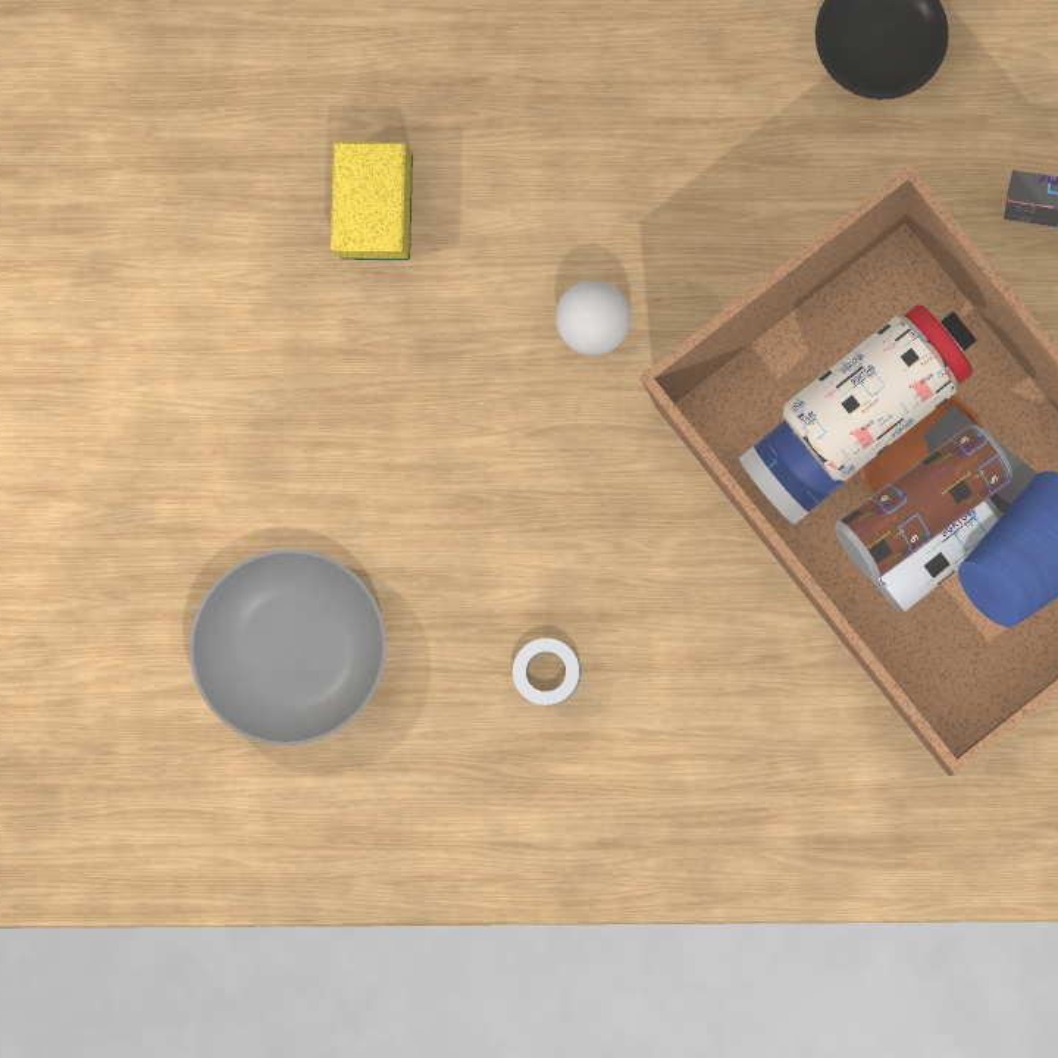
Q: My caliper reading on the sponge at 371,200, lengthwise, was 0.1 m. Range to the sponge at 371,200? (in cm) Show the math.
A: Actual size ≈ 10.0 cm (from the question)
Edges: (370, 258), (373, 142)
Size in the image = √((373 − 370)² + (258 − 142)²) = 116 px
Focal length ≈ 2880 px
Depth = focal length × actual size ÷ size in the image = 2880 × 10.0 ÷ 116 = 248.3 cm
